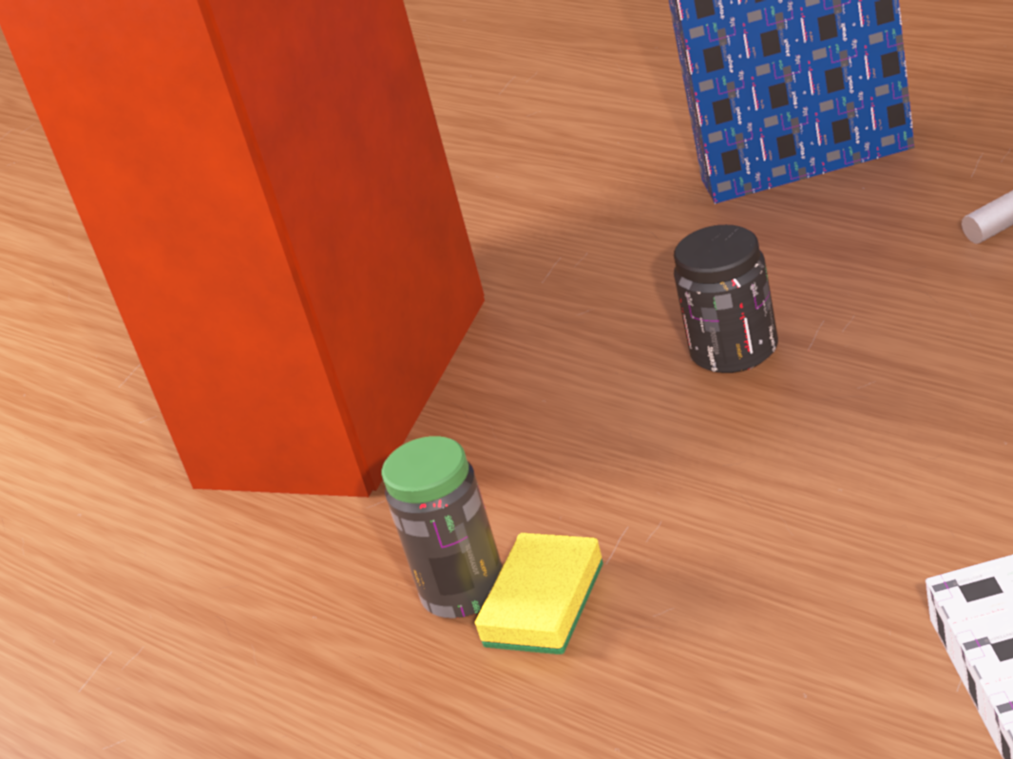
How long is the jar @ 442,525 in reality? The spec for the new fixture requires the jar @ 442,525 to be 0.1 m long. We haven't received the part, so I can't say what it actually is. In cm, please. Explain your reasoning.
Depth ≈ 134.8 cm
Edge pixels: (415, 439), (473, 613)
Span in pixels = sqrt((473 - 415)^2 + (613 - 439)^2) = 183 px
Focal length ≈ 1830 px
True span = depth * span in pixels / focal length = 134.8 * 183 / 1830 = 13.5 cm
